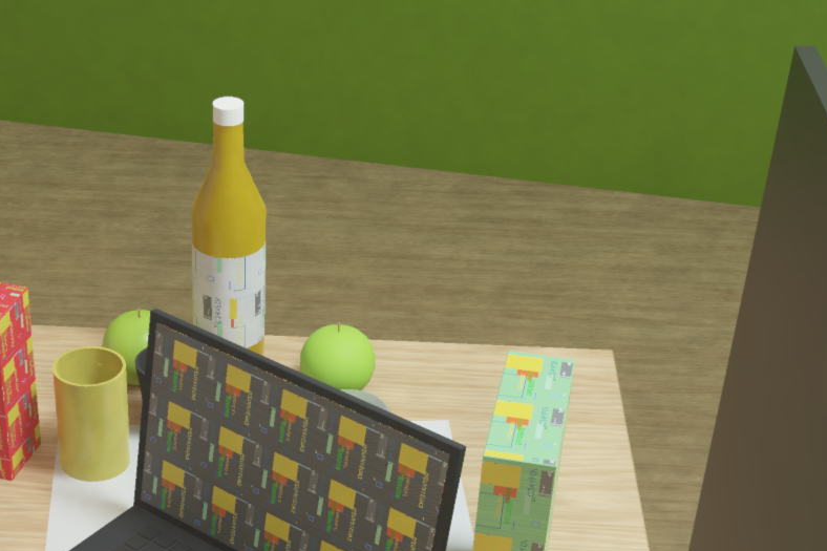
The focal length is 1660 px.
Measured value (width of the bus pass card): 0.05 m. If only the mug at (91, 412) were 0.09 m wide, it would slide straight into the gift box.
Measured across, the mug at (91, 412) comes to 0.07 m.
